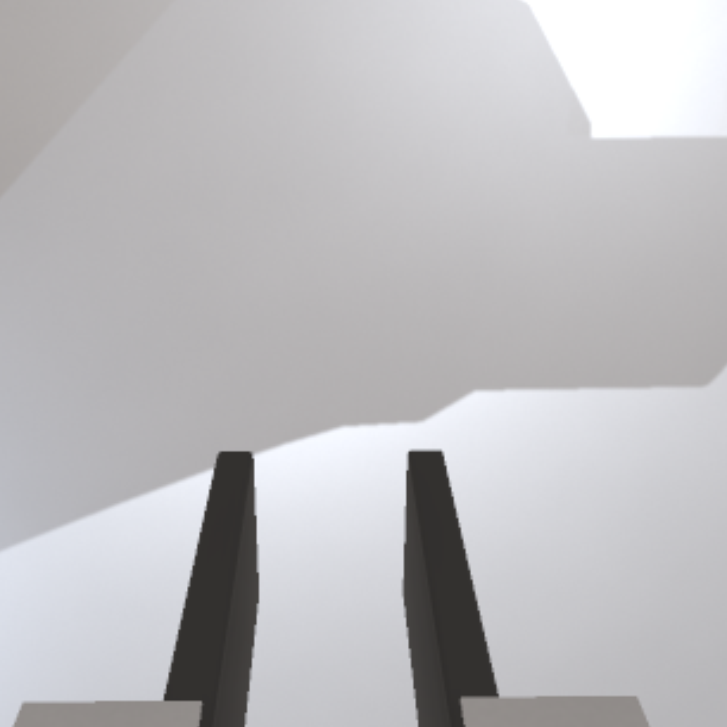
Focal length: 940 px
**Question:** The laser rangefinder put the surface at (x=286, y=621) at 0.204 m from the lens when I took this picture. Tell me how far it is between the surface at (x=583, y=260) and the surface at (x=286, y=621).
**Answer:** Around 0.099 m.

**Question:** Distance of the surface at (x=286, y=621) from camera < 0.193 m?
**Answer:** Nope.

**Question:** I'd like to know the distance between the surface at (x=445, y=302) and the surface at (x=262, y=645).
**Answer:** Around 0.087 m.

